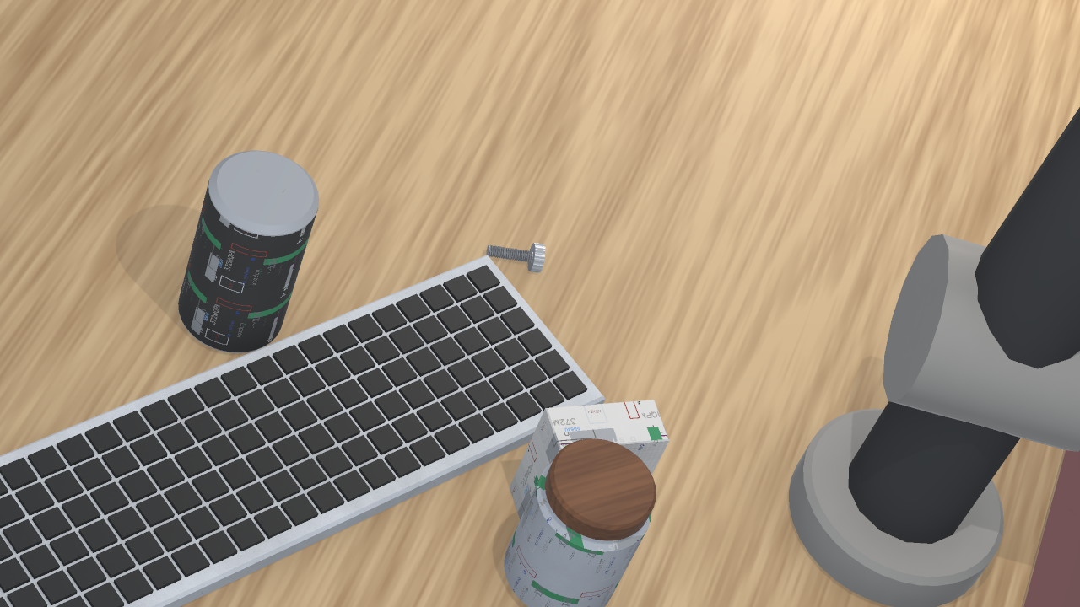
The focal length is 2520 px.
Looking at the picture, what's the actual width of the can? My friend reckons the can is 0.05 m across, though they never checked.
0.07 m

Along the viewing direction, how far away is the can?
1.48 m

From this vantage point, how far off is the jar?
1.42 m

